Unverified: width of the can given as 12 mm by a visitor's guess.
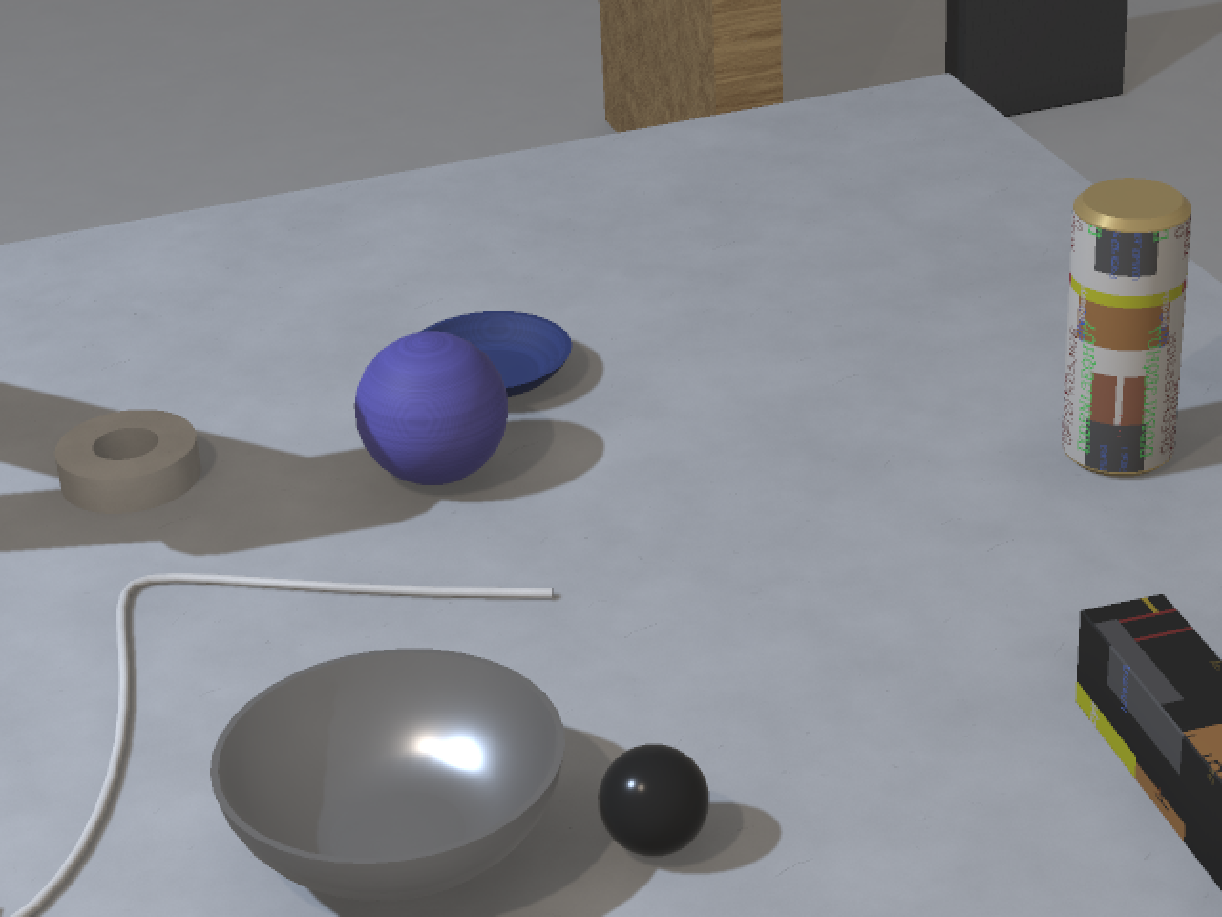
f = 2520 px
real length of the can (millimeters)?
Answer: 140
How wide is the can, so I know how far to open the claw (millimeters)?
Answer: 52
